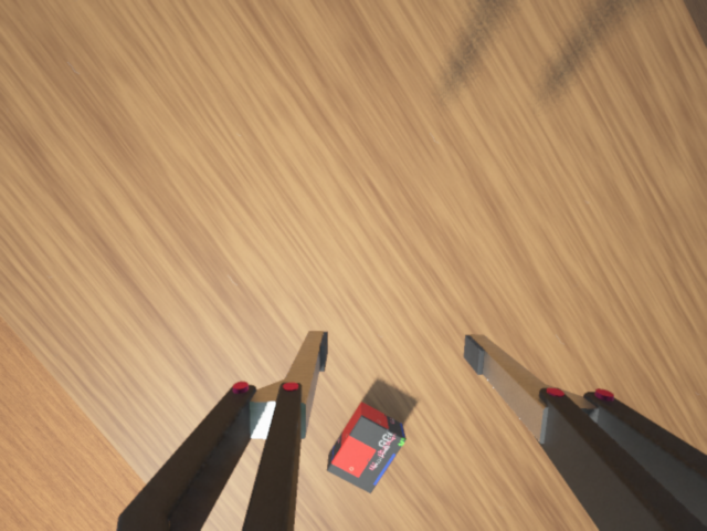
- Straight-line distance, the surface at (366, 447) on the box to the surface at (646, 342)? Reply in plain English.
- Close to 27.4 centimetres.
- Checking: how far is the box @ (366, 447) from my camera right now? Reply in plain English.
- 28.4 centimetres from the camera.
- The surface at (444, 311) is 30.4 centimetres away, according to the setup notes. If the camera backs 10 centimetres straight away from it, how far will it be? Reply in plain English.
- Going by the figure you gave, it's 40.4 centimetres.
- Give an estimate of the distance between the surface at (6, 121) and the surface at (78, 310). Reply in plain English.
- I get 17.6 centimetres.
